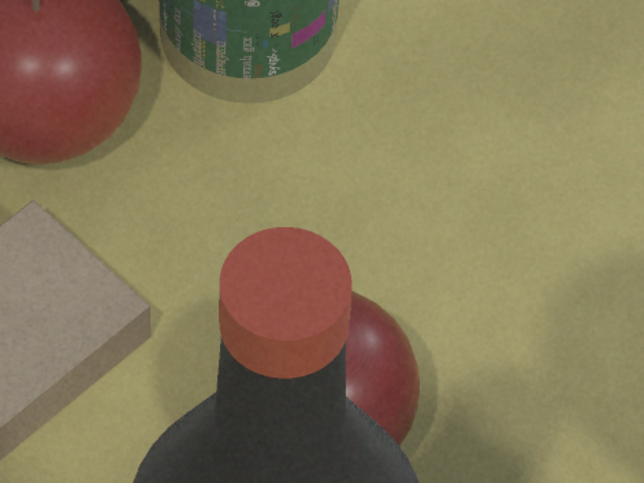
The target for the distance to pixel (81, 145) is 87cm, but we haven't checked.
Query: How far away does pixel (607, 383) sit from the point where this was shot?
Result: 109.3cm.
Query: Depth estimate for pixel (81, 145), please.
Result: 110.3cm.
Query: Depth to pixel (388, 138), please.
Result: 114.1cm.
